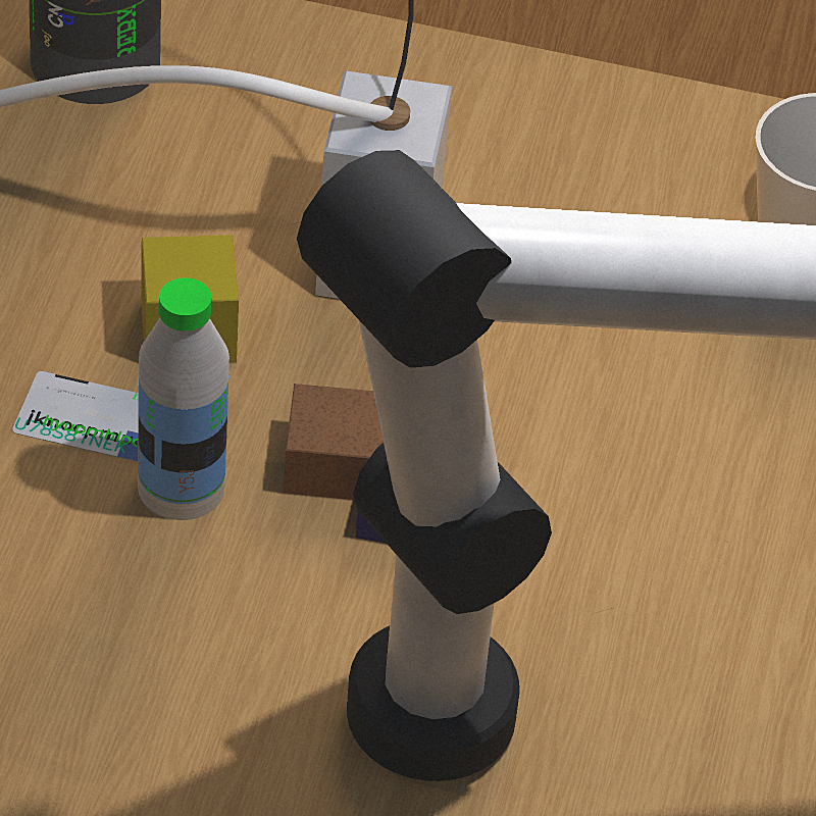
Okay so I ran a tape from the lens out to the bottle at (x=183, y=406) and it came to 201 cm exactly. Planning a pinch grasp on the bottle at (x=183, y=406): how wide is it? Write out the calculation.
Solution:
Depth ≈ 201.0 cm, as given
Endpoints: (139, 398), (228, 399)
Span in the image = √((228 - 139)² + (399 - 398)²) = 89 px
Focal length ≈ 3710 px
True span = depth · span in the image / focal length = 201.0 · 89 / 3710 = 4.8 cm
